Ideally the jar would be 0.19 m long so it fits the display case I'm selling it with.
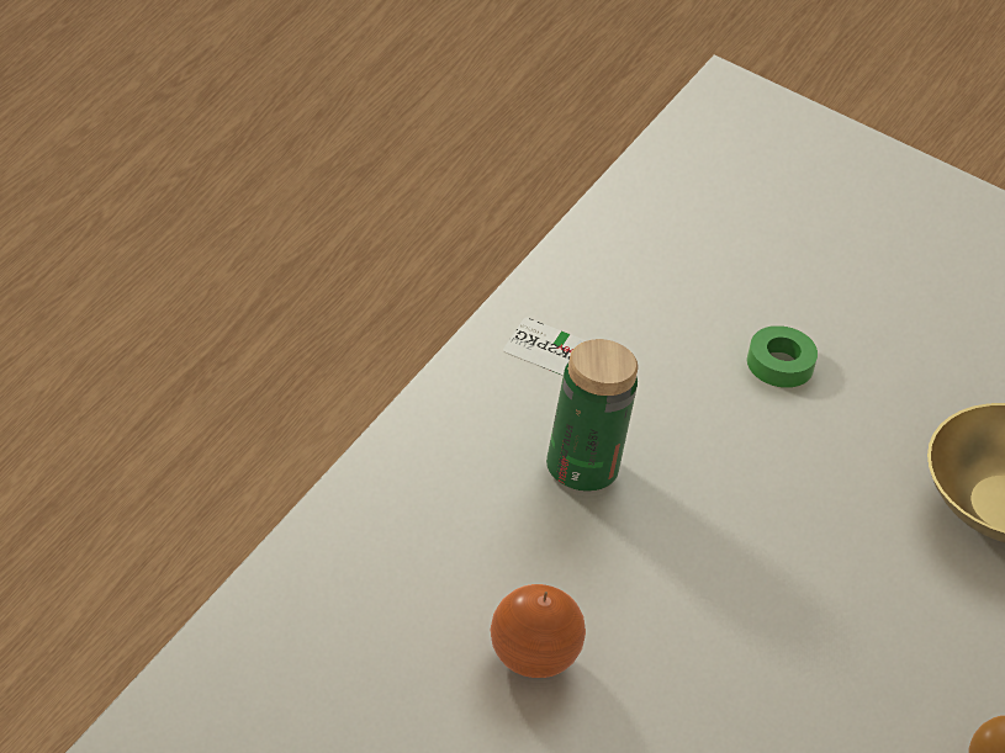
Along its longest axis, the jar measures 0.14 m.
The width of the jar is 0.06 m.
